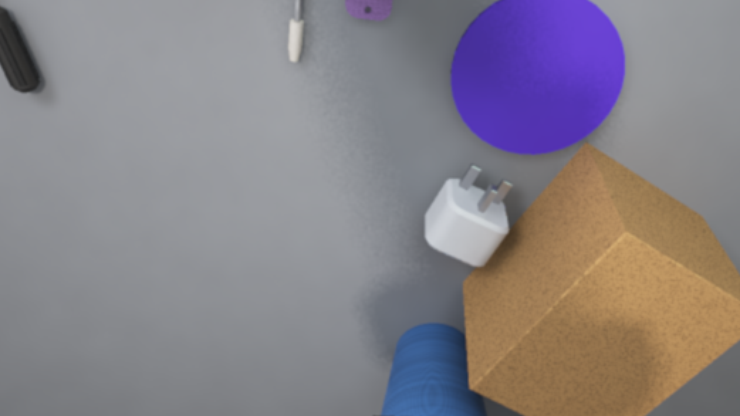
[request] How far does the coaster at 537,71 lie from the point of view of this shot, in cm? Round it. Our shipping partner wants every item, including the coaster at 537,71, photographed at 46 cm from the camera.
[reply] 37 cm.
